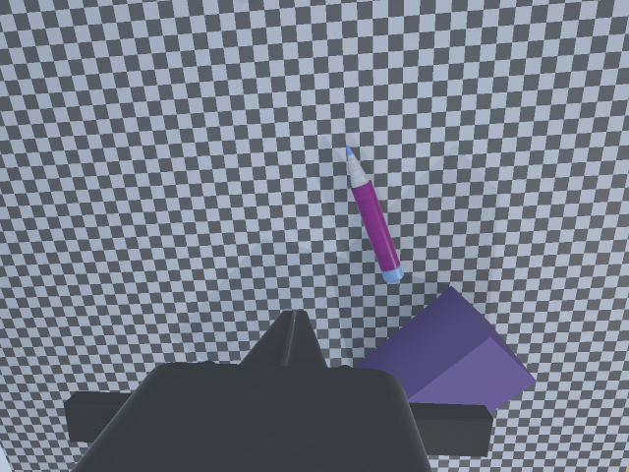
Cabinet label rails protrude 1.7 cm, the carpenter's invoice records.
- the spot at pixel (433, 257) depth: 23 cm
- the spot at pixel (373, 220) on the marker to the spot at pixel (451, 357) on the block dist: 9 cm
